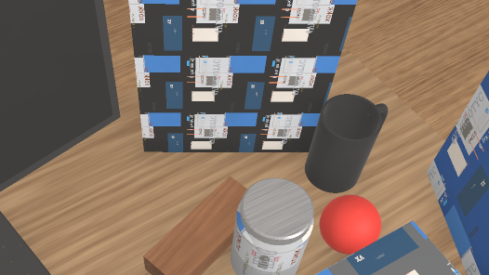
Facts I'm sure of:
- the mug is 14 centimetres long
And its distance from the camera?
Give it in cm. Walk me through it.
Physical size = 14.0 cm (your figure)
Edges: (327, 192), (359, 96)
Size in pixels = √((359 − 327)² + (192 − 96)²) = 101 px
Focal length ≈ 580 px
Distance from the camera = focal length × physical size ÷ size in pixels = 580 × 14.0 ÷ 101 = 80.4 cm
